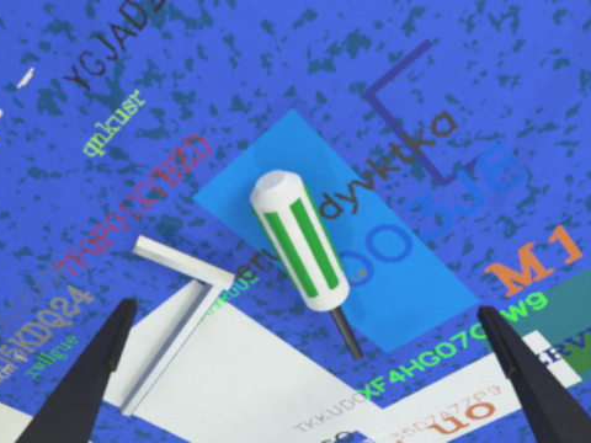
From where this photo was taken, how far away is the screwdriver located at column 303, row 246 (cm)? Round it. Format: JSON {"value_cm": 12}
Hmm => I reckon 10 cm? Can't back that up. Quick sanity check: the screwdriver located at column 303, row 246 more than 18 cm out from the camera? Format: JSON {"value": false}
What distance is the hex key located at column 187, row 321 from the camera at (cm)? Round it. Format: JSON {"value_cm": 15}
